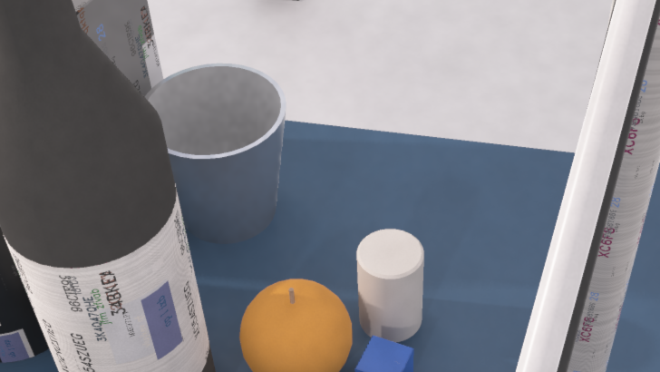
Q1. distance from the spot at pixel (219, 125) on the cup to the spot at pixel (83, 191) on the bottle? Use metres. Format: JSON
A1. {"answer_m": 0.256}

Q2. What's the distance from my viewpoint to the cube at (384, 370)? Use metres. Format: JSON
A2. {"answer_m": 0.526}

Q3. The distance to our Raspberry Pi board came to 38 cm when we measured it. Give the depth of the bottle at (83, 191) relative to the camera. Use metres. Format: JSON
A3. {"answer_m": 0.393}

